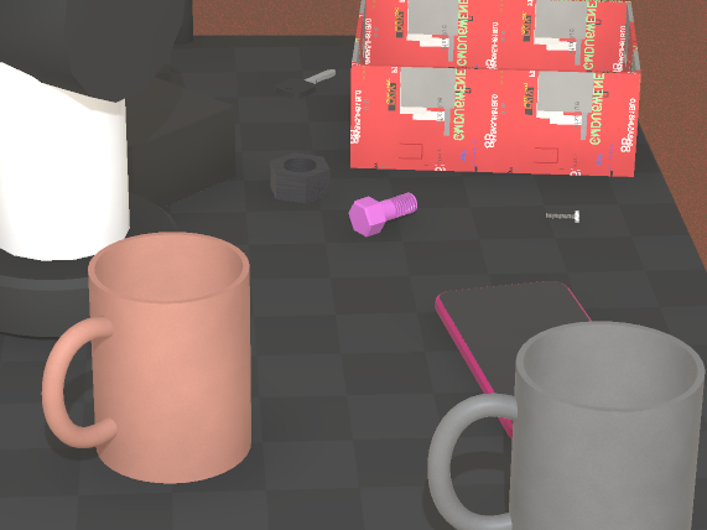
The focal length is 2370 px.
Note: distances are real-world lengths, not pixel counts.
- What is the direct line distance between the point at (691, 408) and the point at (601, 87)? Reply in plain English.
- 44.9cm or so.
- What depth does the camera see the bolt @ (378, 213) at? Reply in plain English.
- It's roughly 134.1cm from the lens.
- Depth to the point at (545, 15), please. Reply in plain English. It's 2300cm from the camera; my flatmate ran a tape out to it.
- About 151cm, going by the photo. Is 2300cm a typo?
